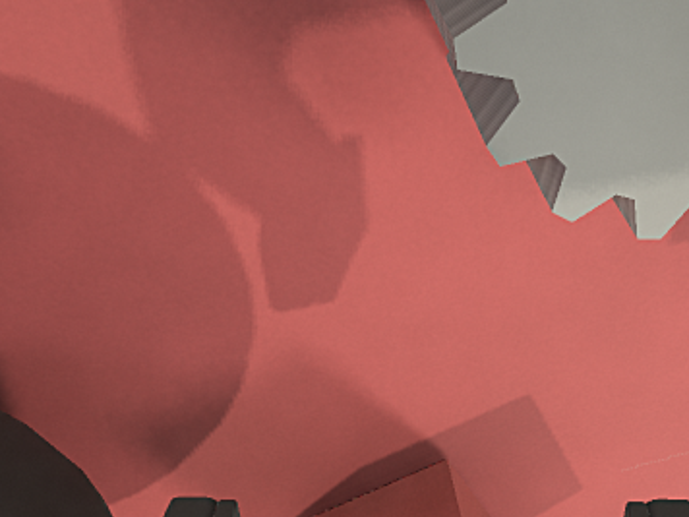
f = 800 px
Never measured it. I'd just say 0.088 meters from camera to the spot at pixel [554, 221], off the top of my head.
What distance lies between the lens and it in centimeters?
10.7 centimeters
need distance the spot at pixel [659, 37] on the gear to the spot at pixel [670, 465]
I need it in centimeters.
9.9 centimeters
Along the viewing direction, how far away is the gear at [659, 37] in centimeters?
7 centimeters
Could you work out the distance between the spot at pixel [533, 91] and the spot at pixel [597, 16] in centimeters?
0.8 centimeters
